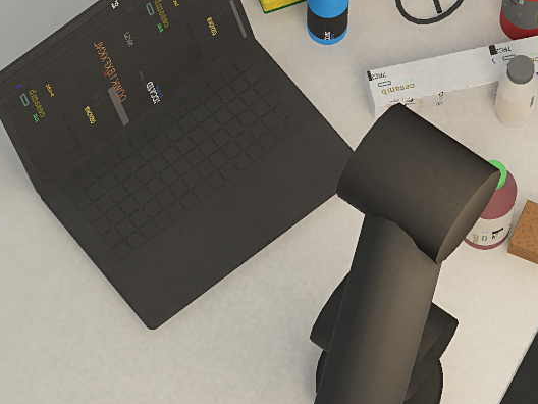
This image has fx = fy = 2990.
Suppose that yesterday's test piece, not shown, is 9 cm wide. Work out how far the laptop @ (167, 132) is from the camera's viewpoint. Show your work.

Real size: about 31.2 cm
Edges: (55, 216), (273, 59)
Size in the image = sqrt((273 - 55)^2 + (216 - 59)^2) = 269 px
Distance = focal length * real size / size in the image = 2990 * 31.2 / 269 = 346.8 cm
